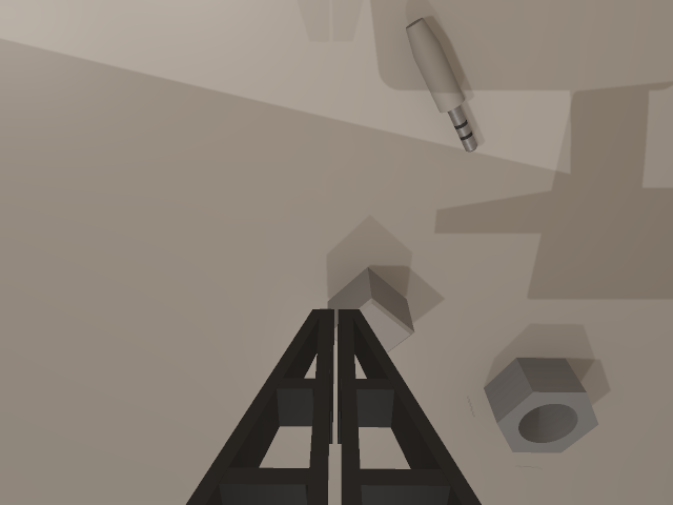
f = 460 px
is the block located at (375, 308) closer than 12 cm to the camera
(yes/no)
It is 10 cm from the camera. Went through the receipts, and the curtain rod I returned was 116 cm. yes
